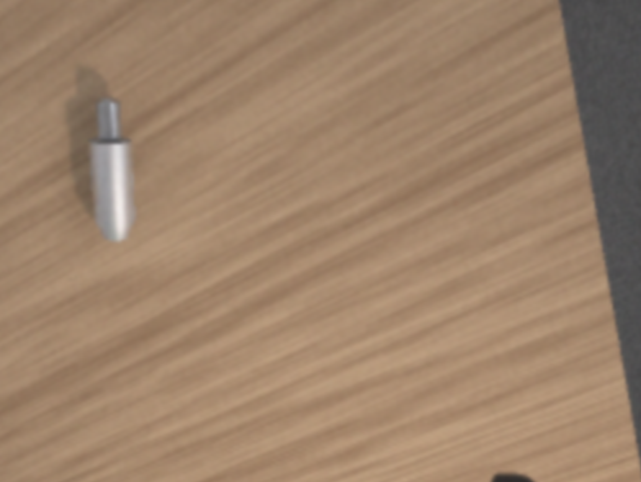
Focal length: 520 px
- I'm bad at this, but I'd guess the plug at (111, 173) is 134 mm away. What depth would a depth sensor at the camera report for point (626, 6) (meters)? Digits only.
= 0.952
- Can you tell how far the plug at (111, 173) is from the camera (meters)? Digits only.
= 0.181
